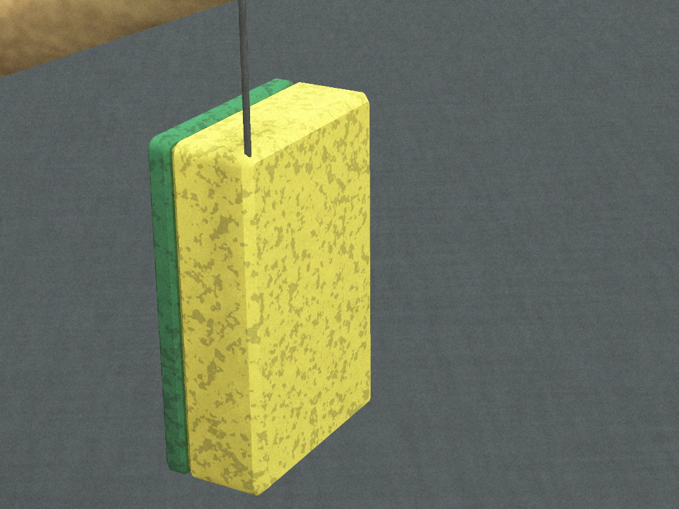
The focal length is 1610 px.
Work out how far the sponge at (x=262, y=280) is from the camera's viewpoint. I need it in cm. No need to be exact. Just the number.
37
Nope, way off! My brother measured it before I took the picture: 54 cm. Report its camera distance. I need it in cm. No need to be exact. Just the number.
54
